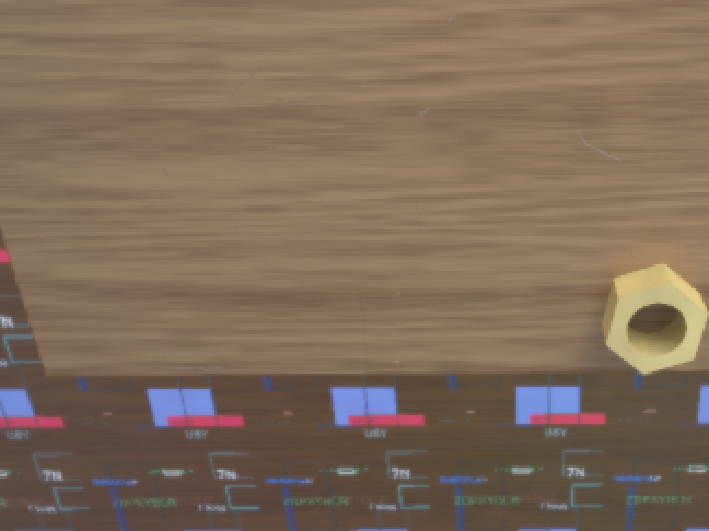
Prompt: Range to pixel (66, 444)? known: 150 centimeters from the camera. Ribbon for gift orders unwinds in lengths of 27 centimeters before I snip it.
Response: It's 150 centimeters, as stated.

